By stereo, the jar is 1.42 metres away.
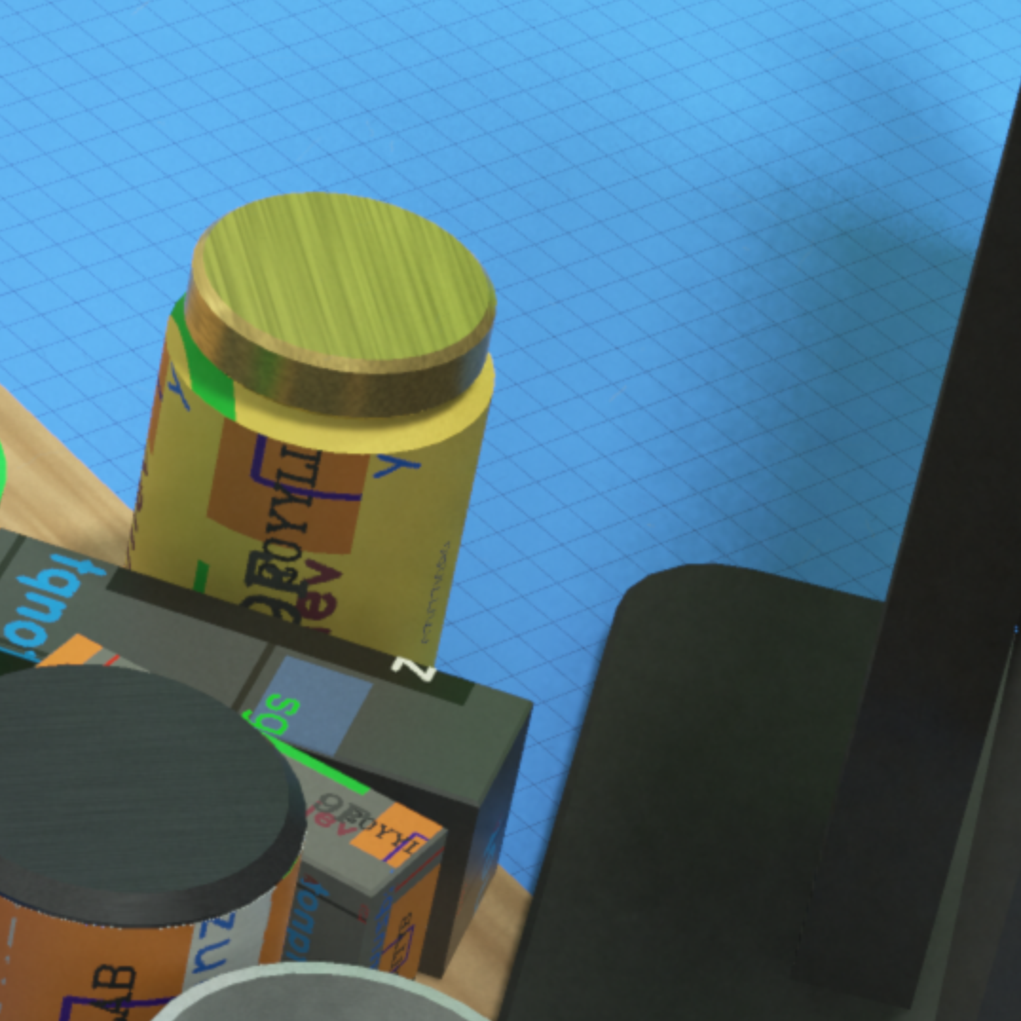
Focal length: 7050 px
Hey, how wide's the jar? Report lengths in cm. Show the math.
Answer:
Distance ≈ 142.0 cm (your figure)
Endpoints: (158, 381), (479, 449)
Size in the image = √((479 - 158)² + (449 - 381)²) = 328 px
Physical size = distance · size in the image / focal length = 142.0 · 328 / 7050 = 6.6 cm
